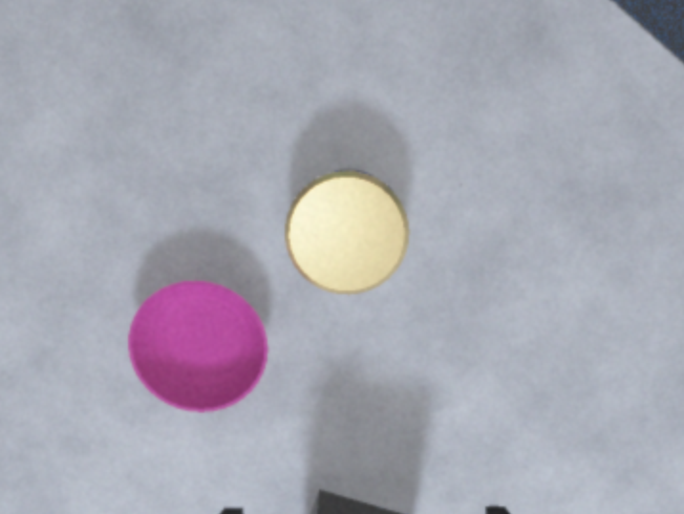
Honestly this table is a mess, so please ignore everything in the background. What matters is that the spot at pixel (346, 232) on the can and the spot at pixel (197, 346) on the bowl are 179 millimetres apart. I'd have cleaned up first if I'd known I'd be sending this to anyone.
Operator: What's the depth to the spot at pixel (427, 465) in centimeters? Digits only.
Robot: 58.3
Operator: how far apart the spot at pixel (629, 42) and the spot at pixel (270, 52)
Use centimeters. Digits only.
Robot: 30
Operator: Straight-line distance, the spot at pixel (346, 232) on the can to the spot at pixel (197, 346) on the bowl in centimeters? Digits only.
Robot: 17.9
